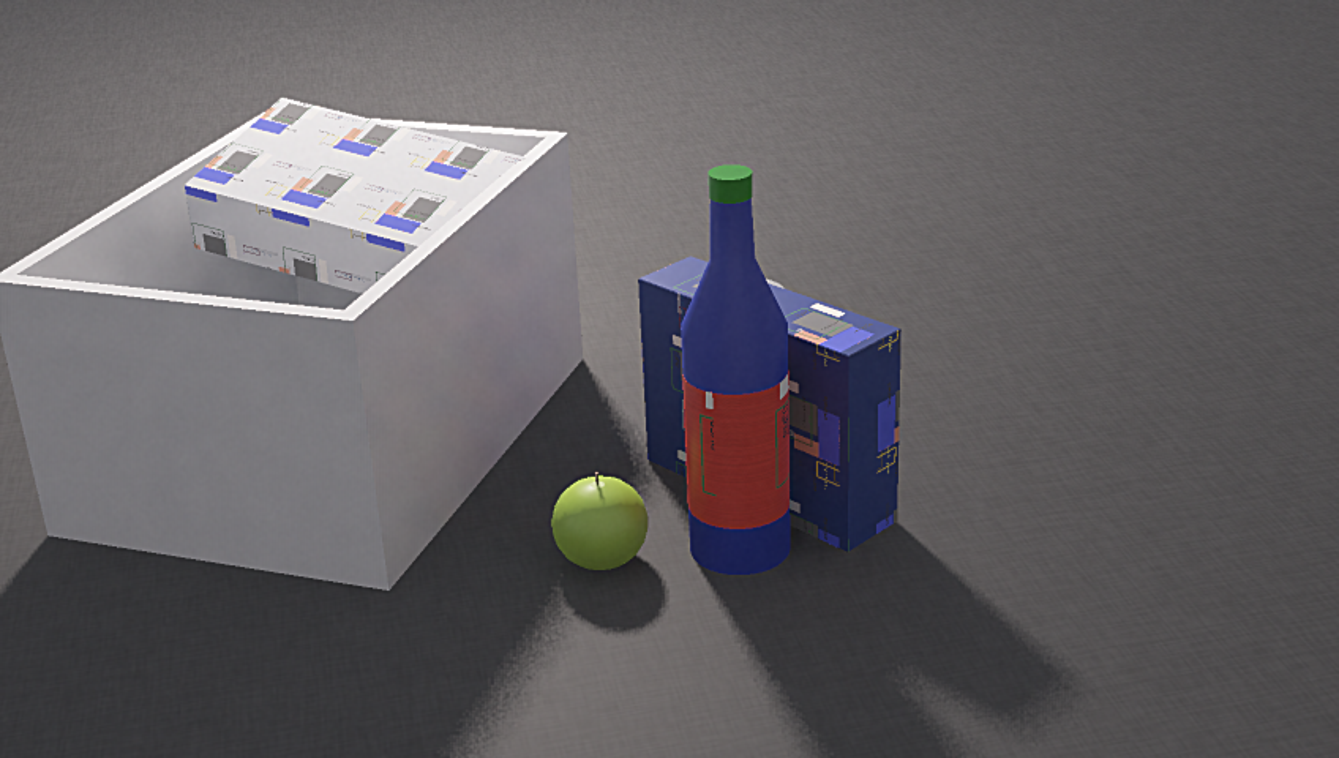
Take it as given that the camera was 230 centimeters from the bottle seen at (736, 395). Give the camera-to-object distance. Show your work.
Depth = 230.0 cm (your figure)
So the depth is 230.0 cm.
